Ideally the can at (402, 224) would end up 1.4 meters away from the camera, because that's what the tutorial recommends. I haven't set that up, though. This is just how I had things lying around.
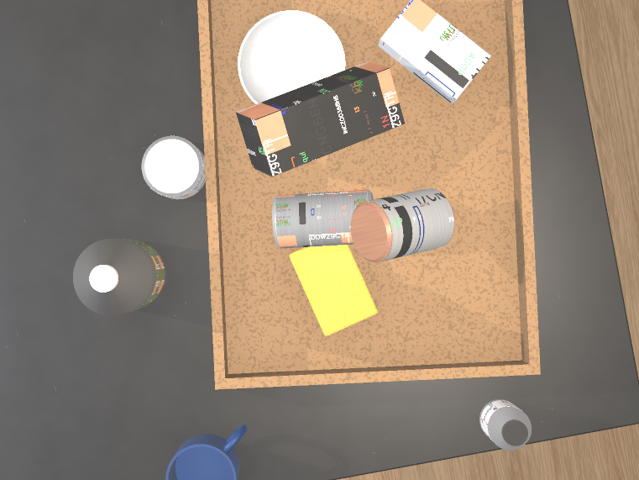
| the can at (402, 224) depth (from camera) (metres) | 2 |
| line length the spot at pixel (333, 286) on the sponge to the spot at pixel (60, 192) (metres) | 0.4 |
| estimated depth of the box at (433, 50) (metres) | 2 |
